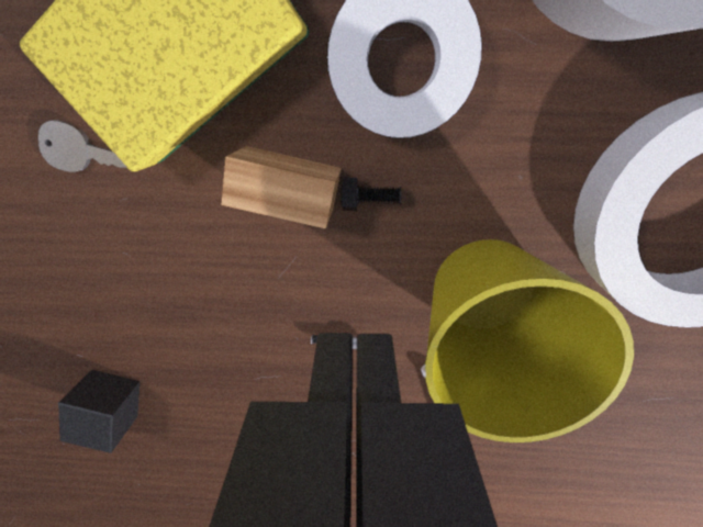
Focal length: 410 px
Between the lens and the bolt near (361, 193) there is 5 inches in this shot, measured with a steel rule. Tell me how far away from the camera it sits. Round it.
5 inches
